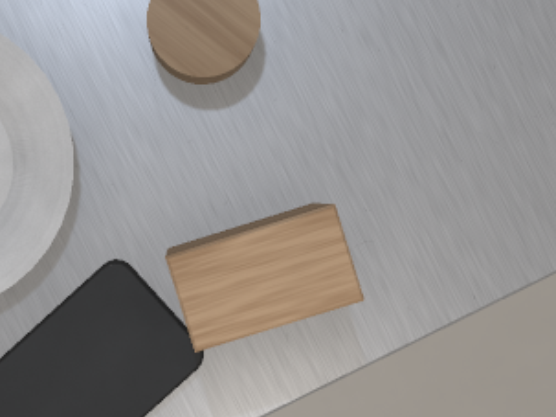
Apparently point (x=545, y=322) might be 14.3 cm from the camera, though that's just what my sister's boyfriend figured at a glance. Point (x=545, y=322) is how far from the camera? 122 cm
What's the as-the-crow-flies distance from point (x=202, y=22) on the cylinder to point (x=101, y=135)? 7.9 cm
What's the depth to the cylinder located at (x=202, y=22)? 39.6 cm
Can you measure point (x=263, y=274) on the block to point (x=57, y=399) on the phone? 13.7 cm
